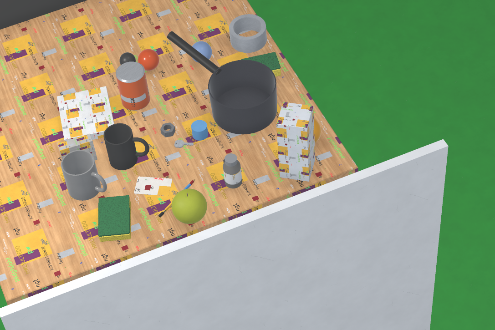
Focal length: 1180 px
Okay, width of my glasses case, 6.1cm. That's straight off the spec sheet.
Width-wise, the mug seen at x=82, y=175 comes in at 8cm.
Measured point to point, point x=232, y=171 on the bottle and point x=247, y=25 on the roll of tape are 55cm apart.
